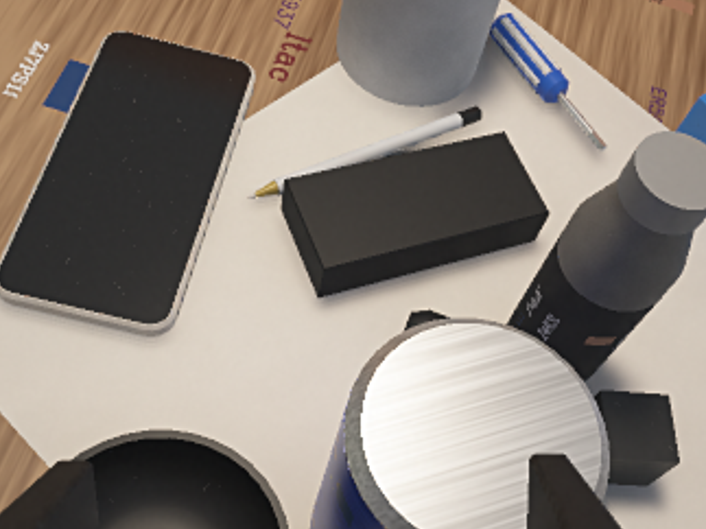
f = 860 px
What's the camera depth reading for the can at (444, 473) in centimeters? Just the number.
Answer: 21.6
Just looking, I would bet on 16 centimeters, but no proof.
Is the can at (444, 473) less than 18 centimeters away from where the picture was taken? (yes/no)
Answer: No
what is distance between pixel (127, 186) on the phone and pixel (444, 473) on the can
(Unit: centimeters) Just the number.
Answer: 21.7
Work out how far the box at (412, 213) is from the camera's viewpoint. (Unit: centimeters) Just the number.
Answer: 37
